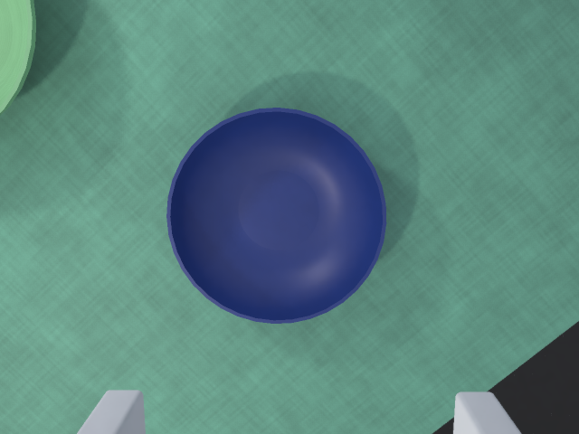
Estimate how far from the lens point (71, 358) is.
49 centimetres
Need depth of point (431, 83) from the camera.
43 centimetres
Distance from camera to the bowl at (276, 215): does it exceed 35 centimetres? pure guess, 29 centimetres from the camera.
yep
